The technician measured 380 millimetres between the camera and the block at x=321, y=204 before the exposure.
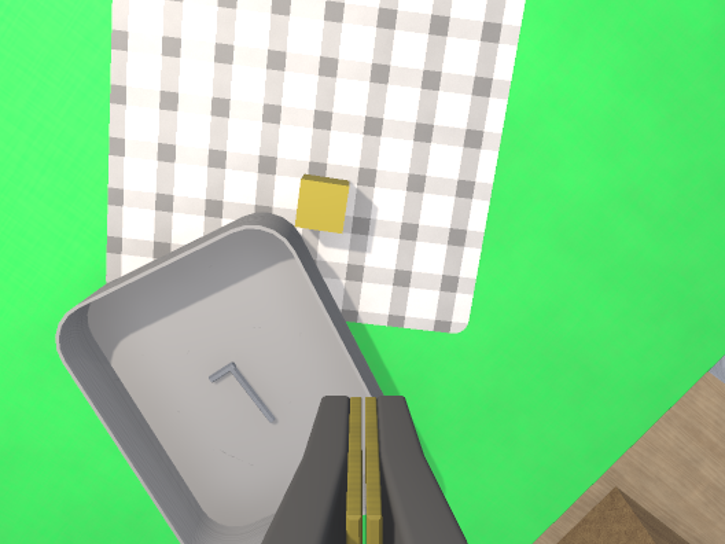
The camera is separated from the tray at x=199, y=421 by 446 millimetres.
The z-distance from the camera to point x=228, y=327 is 428 millimetres.
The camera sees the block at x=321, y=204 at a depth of 380 millimetres.
